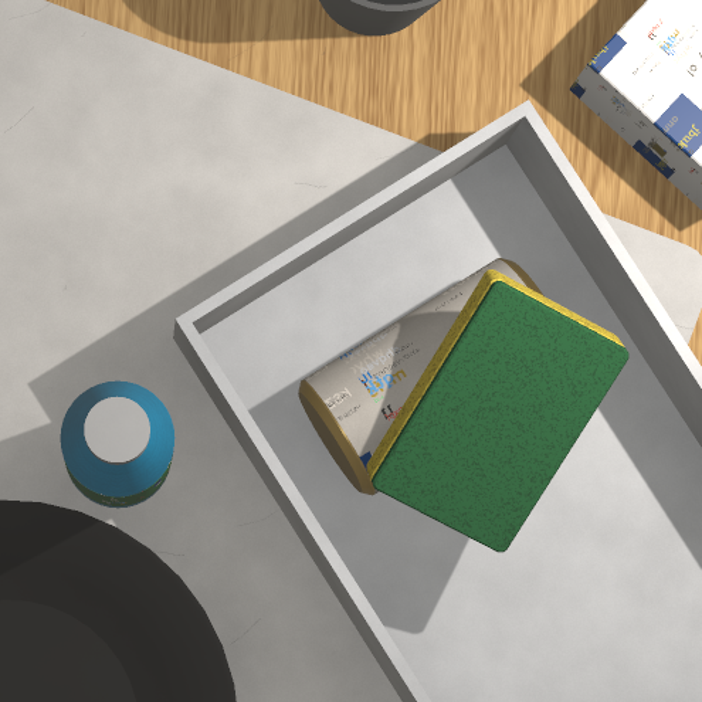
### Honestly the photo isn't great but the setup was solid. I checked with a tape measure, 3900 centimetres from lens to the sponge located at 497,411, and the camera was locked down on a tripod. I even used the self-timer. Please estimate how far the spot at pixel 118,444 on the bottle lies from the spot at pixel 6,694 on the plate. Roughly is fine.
18 centimetres

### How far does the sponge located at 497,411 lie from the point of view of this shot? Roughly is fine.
Roughly 136 centimetres. The 3900 centimetres figure must have the wrong number or unit.

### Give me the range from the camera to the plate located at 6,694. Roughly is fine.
144 centimetres

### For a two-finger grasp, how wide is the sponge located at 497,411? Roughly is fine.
8 centimetres

